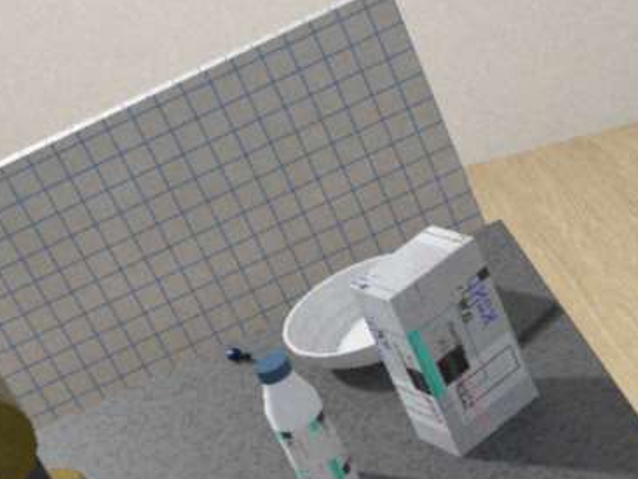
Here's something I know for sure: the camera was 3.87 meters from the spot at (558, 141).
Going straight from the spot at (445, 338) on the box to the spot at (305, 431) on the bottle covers 0.14 meters.
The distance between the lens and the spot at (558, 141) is 3.87 meters.
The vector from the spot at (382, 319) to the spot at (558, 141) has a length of 2.75 meters.
